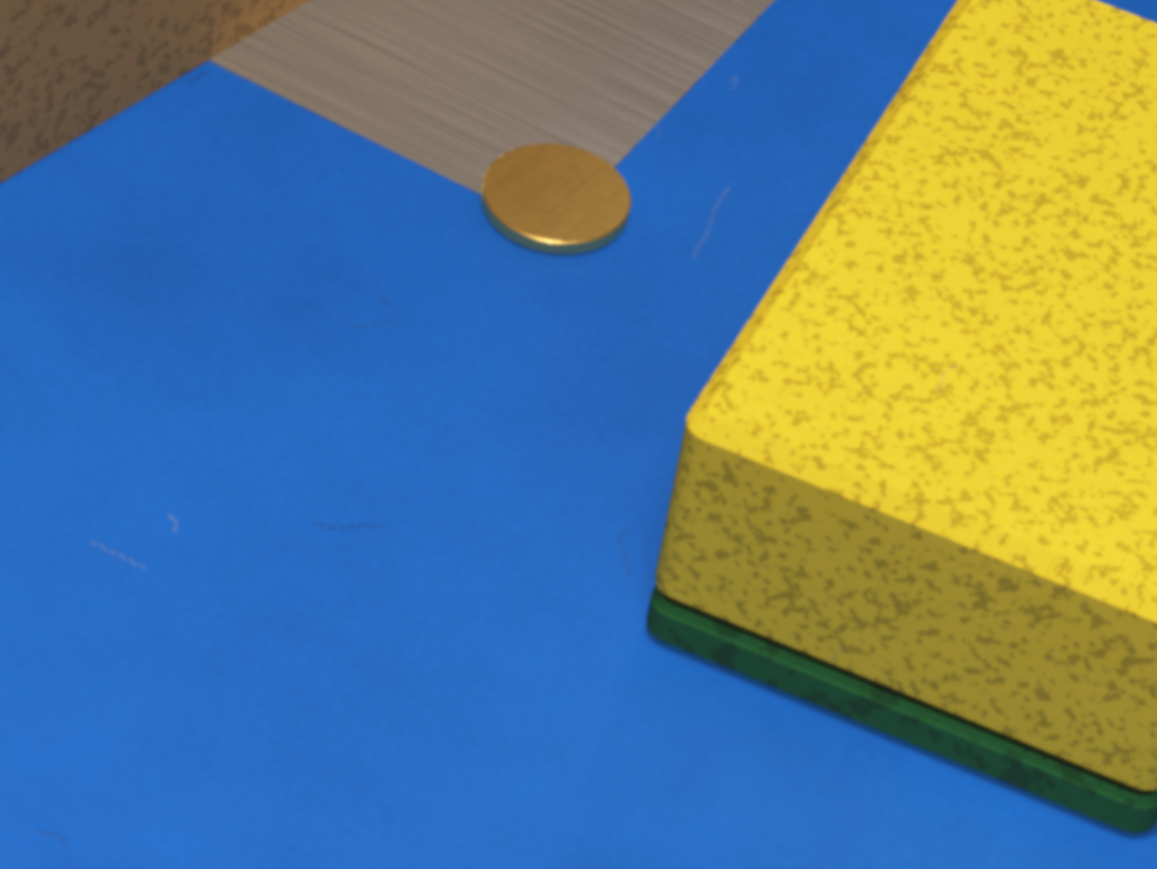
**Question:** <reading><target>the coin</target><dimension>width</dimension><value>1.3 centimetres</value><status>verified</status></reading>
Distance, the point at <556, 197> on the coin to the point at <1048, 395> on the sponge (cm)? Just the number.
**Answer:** 6.2

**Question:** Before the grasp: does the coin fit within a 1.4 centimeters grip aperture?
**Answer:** Yes

